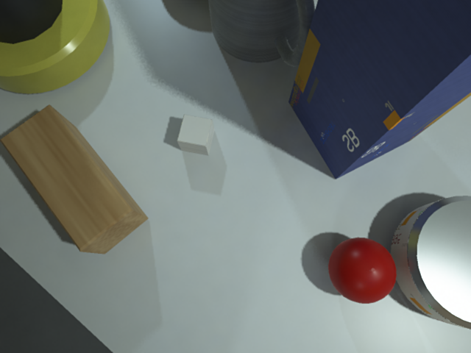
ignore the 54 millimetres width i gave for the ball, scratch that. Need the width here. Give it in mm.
41 millimetres
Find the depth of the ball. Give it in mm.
211 millimetres
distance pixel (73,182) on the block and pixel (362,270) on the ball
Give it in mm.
192 millimetres
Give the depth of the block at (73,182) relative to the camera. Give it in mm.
227 millimetres
